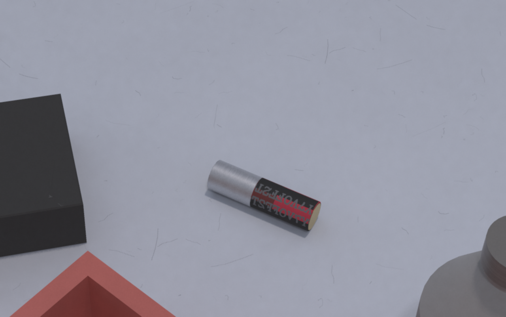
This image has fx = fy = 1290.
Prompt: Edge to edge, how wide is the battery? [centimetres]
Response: 2

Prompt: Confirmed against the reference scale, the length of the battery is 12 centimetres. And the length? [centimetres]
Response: 12

